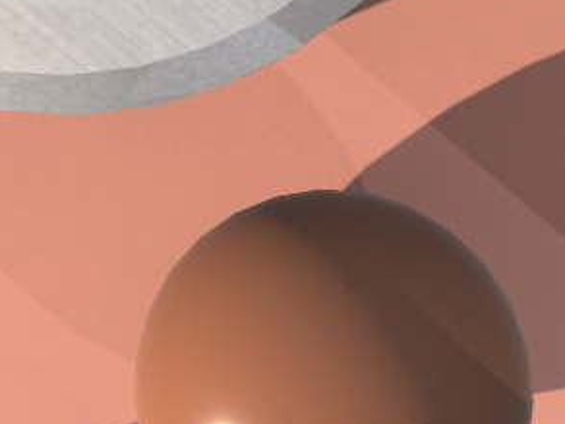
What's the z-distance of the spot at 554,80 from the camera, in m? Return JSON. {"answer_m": 0.124}
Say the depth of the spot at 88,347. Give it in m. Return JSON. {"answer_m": 0.129}
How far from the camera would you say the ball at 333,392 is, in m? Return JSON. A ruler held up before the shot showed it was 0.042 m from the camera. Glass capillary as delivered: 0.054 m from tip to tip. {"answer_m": 0.042}
